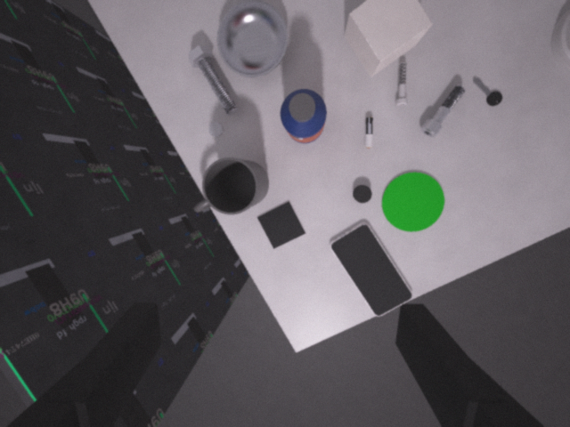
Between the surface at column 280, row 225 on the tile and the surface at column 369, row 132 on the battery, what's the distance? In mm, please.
approximately 198 millimeters
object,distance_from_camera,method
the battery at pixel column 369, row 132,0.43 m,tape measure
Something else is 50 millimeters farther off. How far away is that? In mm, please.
480 millimeters
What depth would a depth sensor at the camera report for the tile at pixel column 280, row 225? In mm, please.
approximately 472 millimeters
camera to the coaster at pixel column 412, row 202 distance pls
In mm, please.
approximately 445 millimeters
